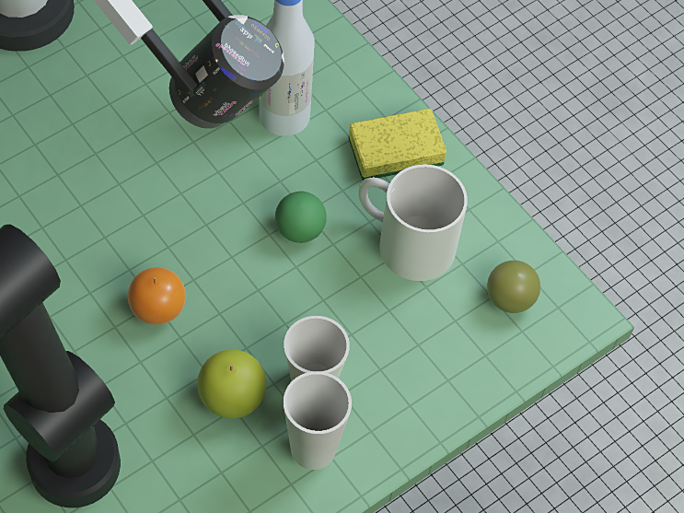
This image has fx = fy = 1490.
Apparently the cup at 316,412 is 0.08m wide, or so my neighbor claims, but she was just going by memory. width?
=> 0.06m
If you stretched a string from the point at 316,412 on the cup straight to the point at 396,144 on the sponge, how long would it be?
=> 0.35m
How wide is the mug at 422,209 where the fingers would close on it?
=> 0.1m
